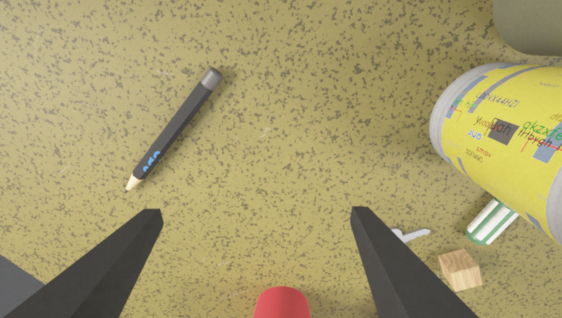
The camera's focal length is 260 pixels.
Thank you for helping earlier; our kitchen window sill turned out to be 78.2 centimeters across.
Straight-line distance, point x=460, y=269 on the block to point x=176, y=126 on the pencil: 22.2 centimeters.
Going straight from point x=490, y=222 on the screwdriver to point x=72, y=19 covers 29.2 centimeters.
